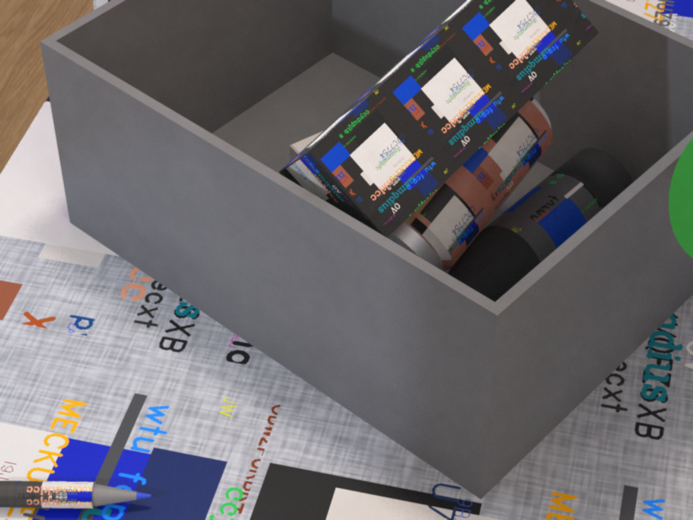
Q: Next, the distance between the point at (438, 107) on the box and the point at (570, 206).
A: 18 centimeters
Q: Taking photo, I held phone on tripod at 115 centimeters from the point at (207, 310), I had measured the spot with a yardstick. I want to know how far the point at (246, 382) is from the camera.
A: 110.7 centimeters
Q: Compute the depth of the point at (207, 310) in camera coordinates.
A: 115 centimeters
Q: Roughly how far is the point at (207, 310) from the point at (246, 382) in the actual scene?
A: 7.2 centimeters
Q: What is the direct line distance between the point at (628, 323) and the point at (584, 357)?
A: 5.2 centimeters
